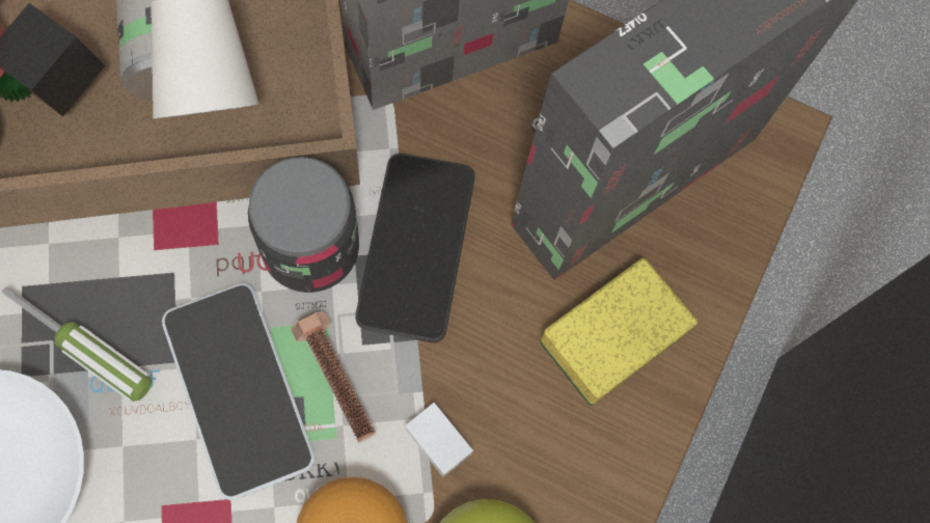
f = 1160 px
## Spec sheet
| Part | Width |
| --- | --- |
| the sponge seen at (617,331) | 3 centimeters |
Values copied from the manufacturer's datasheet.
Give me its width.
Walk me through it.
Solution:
Physical span ≈ 3.0 cm (as stated)
No estimate is needed, so the answer is 3.0 cm.
